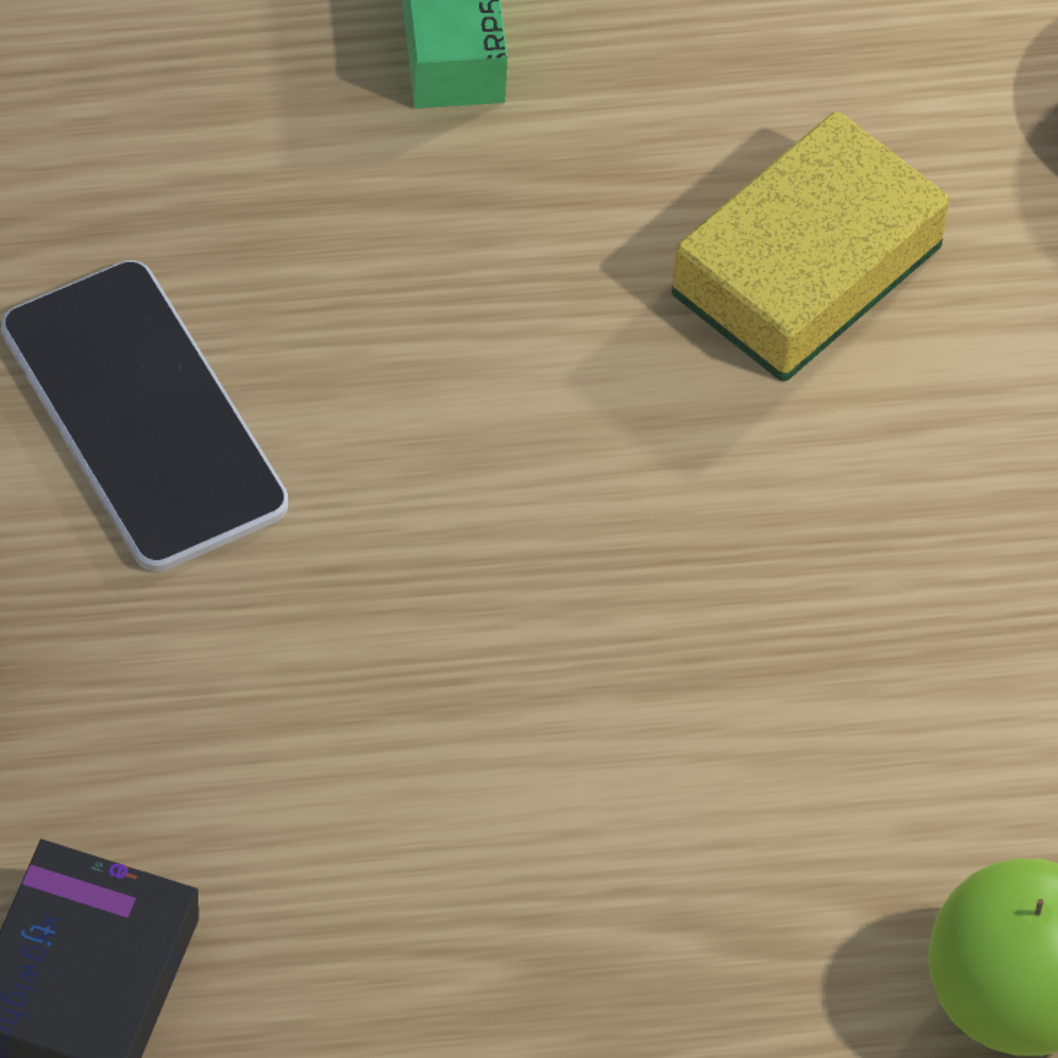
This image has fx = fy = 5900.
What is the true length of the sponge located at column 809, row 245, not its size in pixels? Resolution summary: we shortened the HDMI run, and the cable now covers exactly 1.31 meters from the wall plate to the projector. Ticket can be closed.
0.12 meters
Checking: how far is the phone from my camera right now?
2.66 meters
